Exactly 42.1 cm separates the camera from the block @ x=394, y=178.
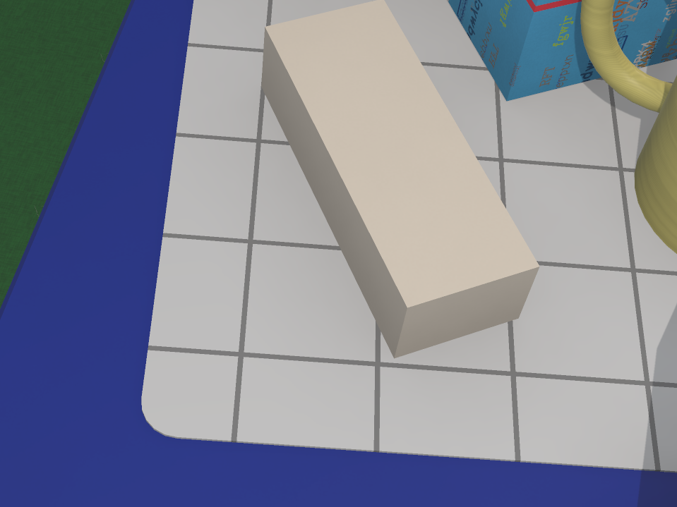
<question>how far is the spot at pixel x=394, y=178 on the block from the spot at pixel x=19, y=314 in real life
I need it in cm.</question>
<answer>13.4 cm</answer>
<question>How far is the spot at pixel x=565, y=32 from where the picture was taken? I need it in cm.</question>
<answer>46.5 cm</answer>
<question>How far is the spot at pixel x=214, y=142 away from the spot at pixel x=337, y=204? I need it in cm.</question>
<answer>6.1 cm</answer>
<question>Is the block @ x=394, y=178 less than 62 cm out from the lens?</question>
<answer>yep</answer>
